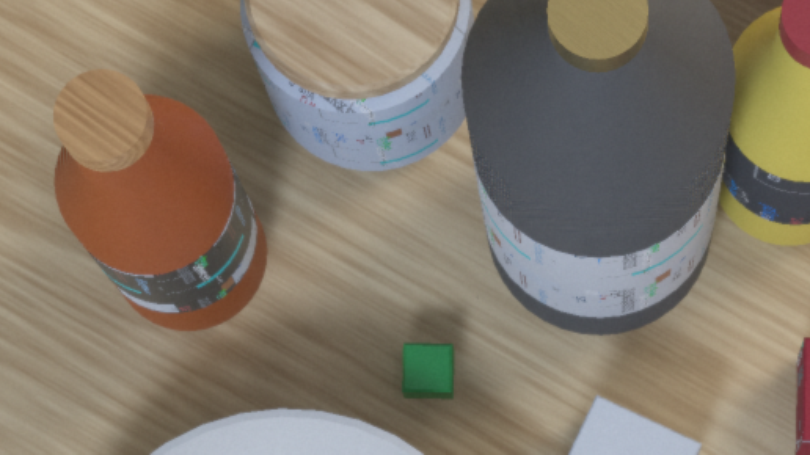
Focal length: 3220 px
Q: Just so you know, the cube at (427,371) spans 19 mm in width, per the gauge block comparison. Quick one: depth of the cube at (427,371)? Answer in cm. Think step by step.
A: Real span = 1.9 cm (given)
Edges: (402, 371), (452, 371)
Span in the image = 452 − 402 = 50 px
Distance = focal length × real span / span in the image = 3220 × 1.9 / 50 = 122.4 cm
